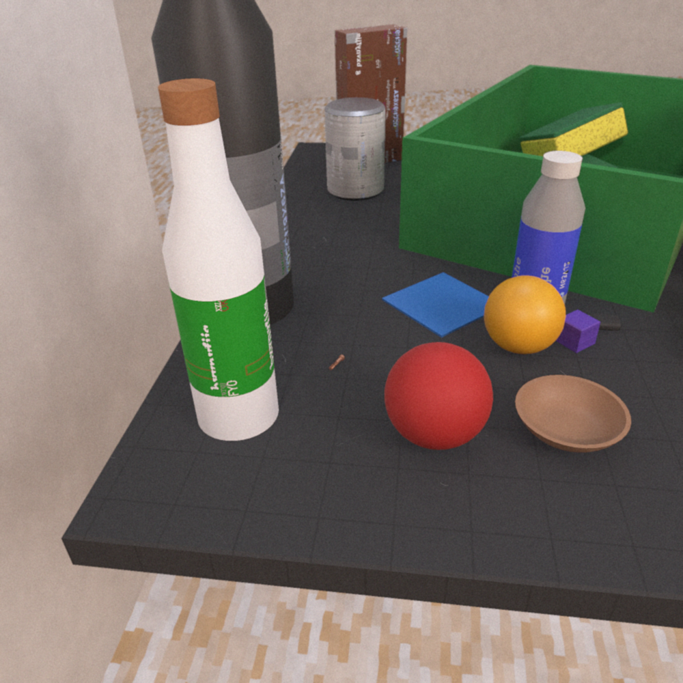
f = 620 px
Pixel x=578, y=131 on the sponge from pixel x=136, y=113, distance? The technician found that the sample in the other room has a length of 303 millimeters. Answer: about 3664 millimeters
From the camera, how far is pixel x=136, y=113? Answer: about 3858 millimeters
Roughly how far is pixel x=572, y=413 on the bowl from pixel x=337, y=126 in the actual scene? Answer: about 458 millimeters
